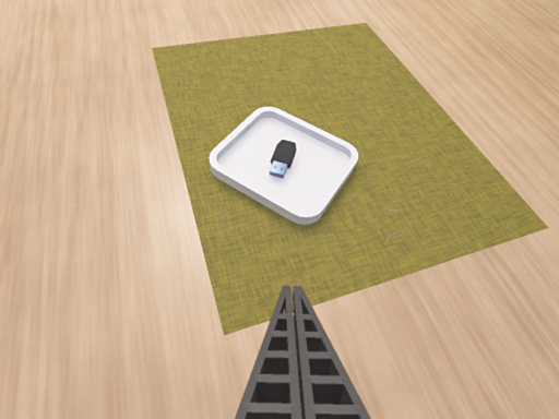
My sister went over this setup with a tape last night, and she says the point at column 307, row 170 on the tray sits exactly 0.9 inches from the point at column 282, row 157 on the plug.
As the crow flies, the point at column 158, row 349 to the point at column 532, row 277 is 9.9 inches.
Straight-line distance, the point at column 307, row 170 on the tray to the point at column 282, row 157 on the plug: 0.9 inches.
